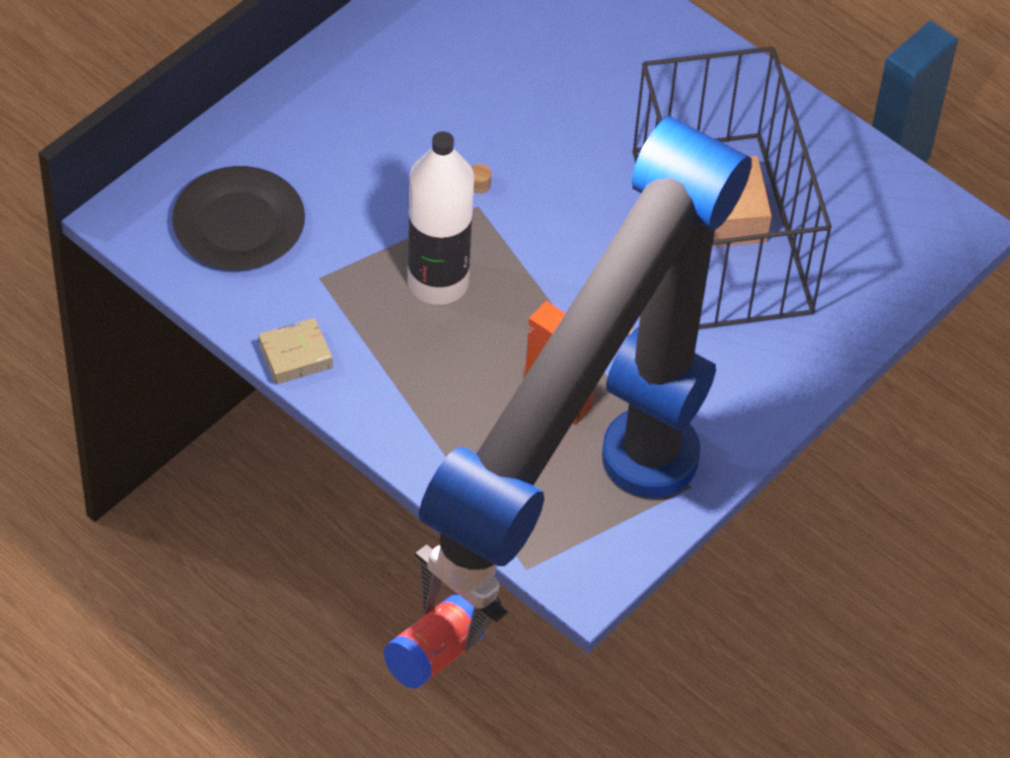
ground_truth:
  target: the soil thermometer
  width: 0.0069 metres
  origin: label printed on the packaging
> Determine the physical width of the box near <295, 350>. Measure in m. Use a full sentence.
Width-wise, the box near <295, 350> comes in at 0.09 metres.
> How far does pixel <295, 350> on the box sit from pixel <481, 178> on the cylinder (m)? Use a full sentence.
Taking depth into account, pixel <481, 178> on the cylinder and pixel <295, 350> on the box are 0.41 metres apart.
